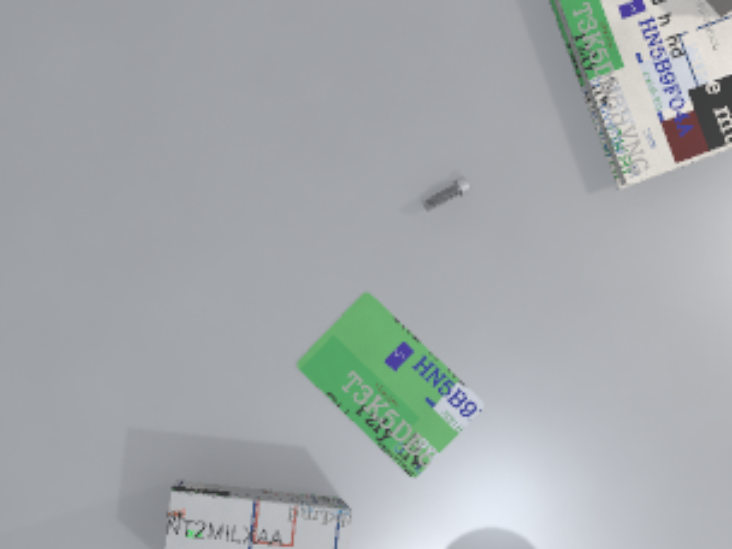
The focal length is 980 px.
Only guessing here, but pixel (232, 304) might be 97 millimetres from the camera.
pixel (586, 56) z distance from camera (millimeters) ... 532
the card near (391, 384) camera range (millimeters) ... 510
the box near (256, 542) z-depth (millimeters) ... 443
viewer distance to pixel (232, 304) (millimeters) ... 506
